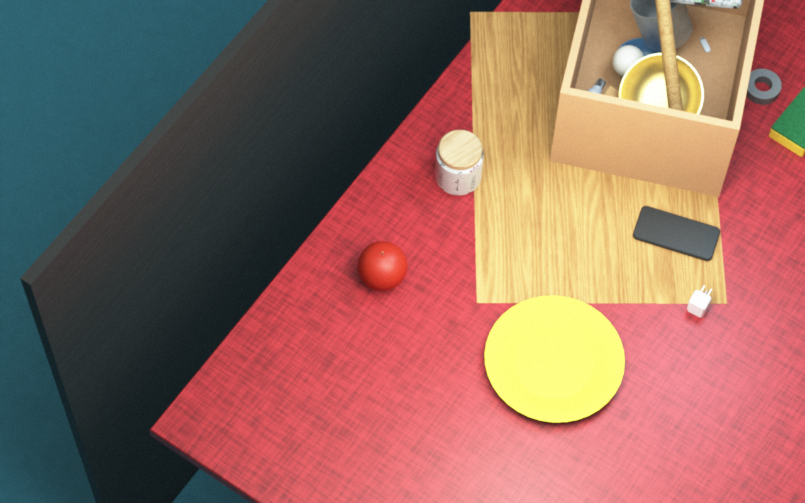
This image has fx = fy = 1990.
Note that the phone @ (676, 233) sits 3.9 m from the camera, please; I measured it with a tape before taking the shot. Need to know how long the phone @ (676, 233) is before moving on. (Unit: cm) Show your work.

Distance = 390.0 cm, as given
Edges: (637, 221), (716, 245)
Span in the image = sqrt((716 - 637)^2 + (245 - 221)^2) = 83 px
Actual span = distance * span in the image / focal length = 390.0 * 83 / 1990 = 16.3 cm
